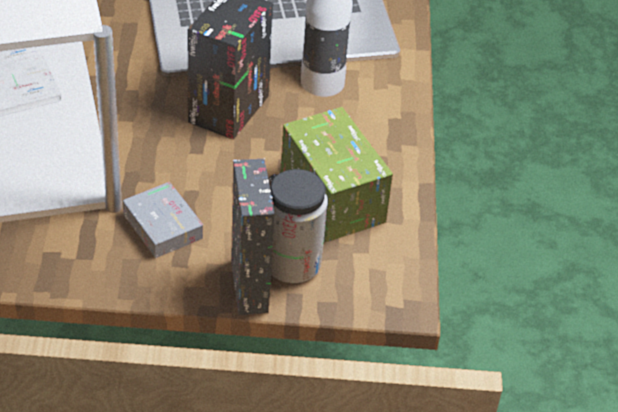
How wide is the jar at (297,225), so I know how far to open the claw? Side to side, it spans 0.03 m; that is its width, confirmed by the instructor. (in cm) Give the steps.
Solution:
Physical size = 3.0 cm (as stated)
So the width is 3.0 cm.
